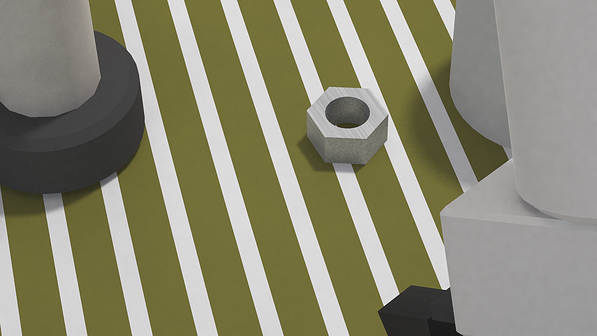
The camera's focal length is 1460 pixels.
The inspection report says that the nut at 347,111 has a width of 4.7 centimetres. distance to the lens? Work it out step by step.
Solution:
Actual size = 4.7 cm, as given
Opposite edges: (307, 123), (388, 127)
Apparent size = √((388 - 307)² + (127 - 123)²) = 81 px
Depth = focal length · actual size / apparent size = 1460 · 4.7 / 81 = 84.7 cm
